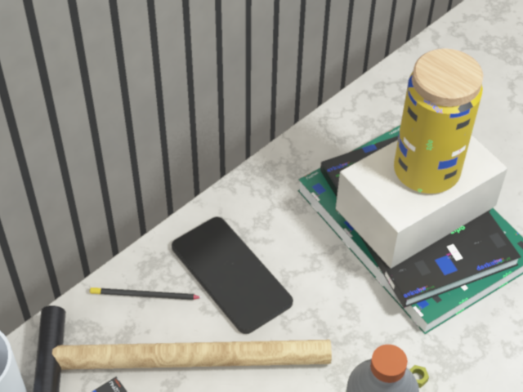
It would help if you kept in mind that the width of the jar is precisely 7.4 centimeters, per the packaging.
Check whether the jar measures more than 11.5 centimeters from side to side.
no
